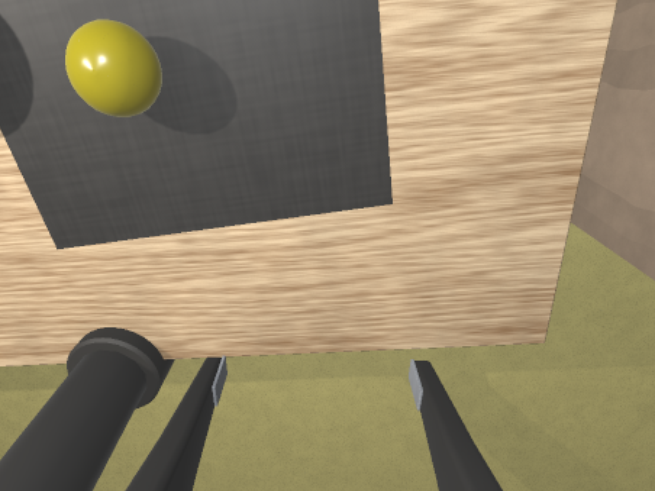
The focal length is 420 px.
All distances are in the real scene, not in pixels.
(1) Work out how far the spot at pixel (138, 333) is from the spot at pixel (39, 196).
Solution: Around 14.6 centimetres.
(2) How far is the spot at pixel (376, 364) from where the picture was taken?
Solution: Around 127.9 centimetres.
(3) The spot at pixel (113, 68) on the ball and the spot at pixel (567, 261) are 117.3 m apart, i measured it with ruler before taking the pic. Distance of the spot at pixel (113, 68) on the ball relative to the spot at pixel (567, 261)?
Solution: 117.3 m can't be right. It looks like about 117.3 centimetres.
